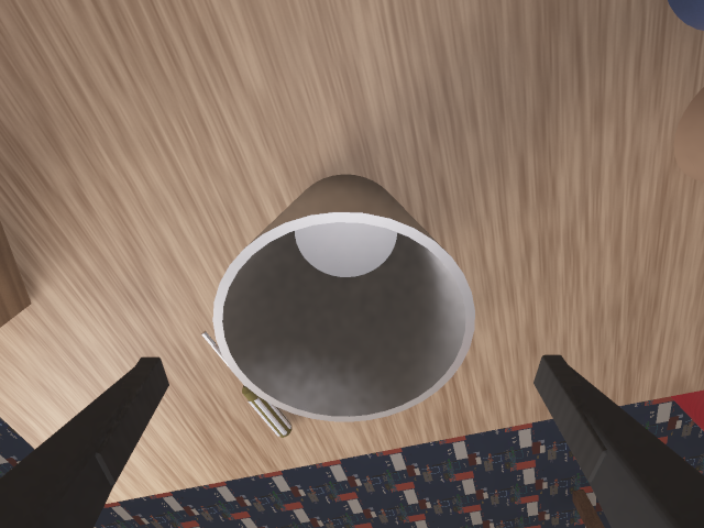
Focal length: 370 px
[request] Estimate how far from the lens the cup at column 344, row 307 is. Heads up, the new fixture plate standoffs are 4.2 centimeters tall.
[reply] Approx. 19 centimeters.
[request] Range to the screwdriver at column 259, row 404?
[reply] Approx. 24.6 centimeters.
